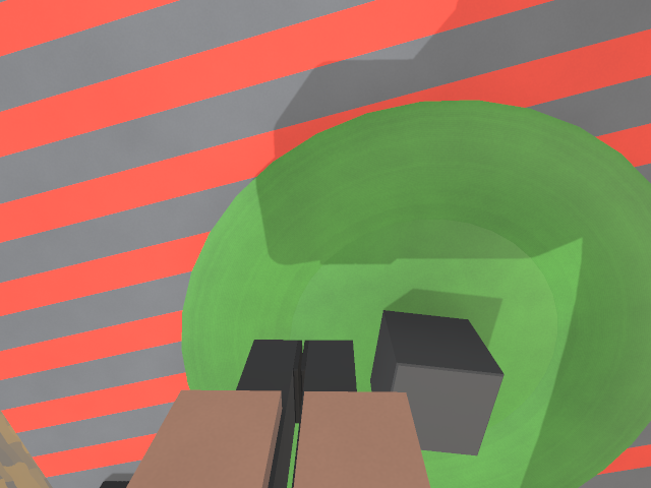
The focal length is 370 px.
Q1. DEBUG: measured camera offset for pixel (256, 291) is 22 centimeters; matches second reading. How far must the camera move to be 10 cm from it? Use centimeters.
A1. 12

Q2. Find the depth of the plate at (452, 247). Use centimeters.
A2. 21.8

